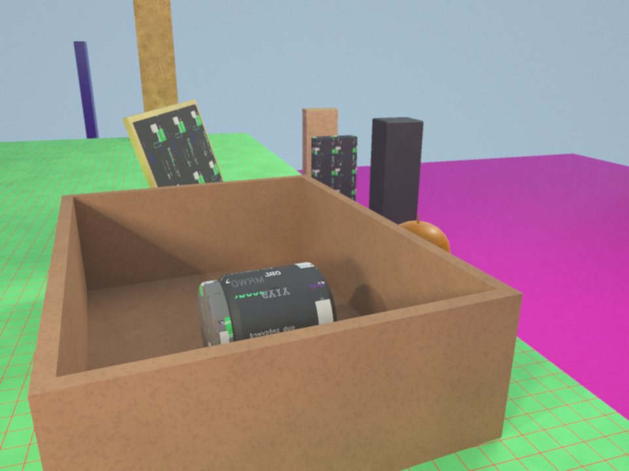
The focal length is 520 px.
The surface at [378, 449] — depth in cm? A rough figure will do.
~35 cm
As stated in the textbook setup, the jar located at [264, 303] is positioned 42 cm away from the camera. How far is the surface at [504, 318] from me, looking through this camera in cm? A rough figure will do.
~36 cm
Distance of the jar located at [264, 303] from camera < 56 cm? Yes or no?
Yes
